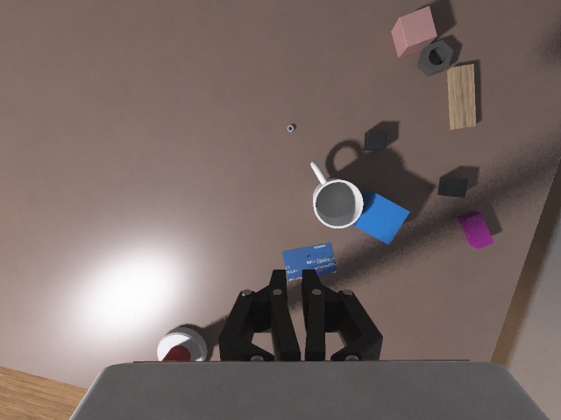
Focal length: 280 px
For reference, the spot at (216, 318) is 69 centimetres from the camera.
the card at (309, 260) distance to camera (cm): 64.4
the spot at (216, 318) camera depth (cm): 69
